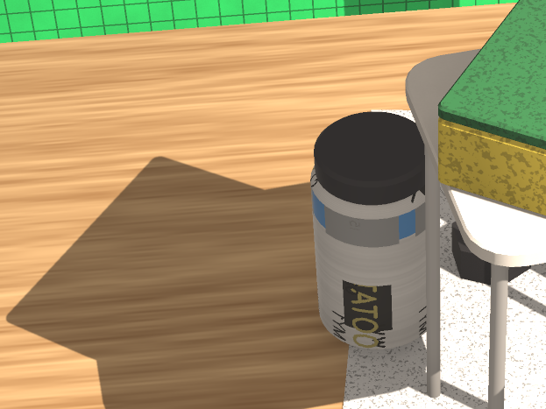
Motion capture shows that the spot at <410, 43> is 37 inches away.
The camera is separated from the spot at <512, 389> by 29.4 inches.
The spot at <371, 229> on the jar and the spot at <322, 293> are 2.2 inches apart.
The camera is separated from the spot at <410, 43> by 37 inches.
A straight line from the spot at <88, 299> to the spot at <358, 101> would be 7.4 inches long.
